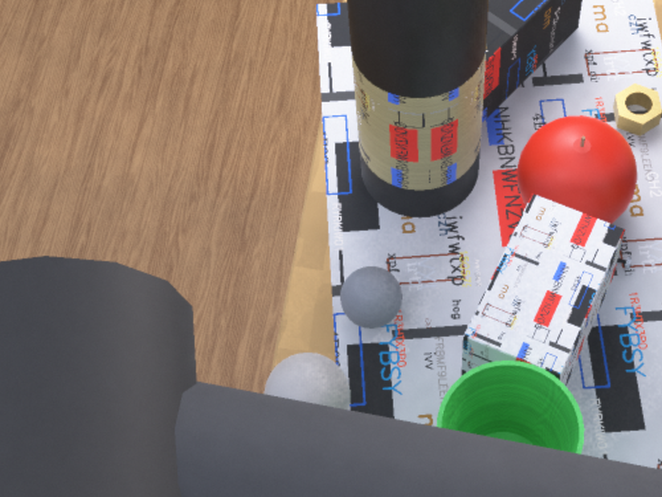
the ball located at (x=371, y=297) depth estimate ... 925 millimeters
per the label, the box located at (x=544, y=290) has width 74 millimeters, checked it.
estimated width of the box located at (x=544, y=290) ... 74 millimeters
